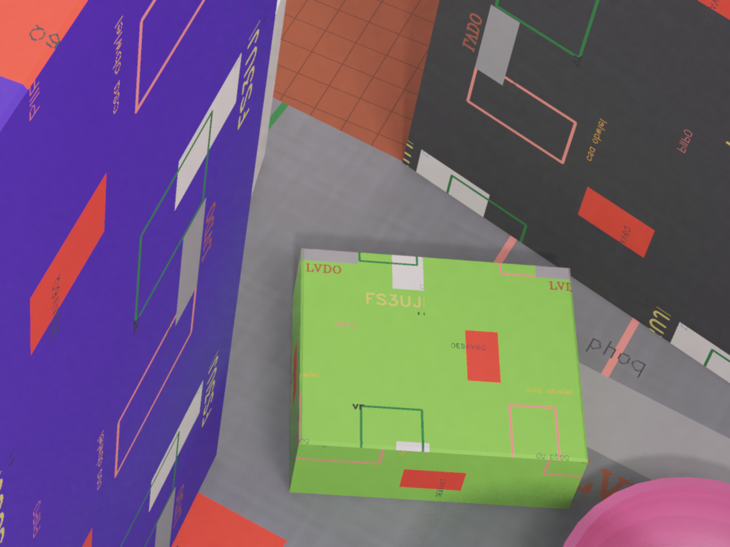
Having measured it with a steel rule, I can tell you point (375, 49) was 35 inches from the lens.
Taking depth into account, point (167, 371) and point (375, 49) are 13.3 inches apart.
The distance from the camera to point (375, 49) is 35 inches.
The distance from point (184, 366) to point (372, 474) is 5.4 inches.
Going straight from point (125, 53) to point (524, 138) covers 15.4 inches.
